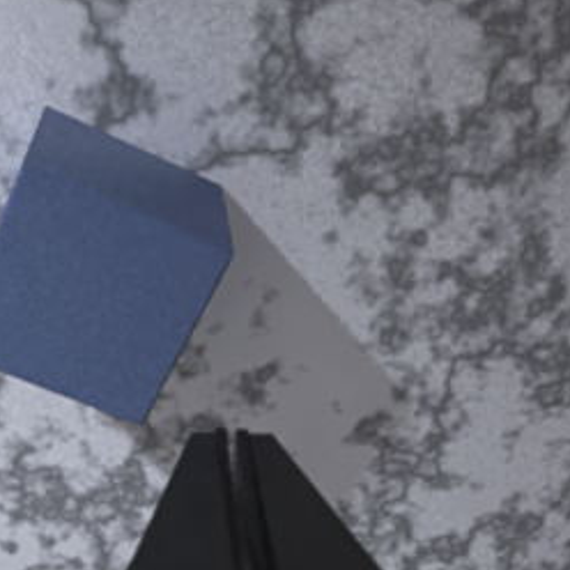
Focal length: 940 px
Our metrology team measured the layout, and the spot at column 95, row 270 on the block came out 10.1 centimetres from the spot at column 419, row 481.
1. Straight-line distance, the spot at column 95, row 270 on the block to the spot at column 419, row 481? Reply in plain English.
It's 10.1 centimetres, as stated.
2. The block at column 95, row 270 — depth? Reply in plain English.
The depth is 14.6 centimetres.
